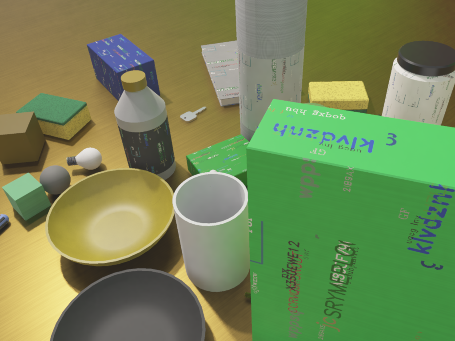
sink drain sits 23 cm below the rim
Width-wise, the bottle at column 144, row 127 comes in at 6 cm.
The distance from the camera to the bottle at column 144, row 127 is 55 cm.
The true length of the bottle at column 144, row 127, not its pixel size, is 14 cm.
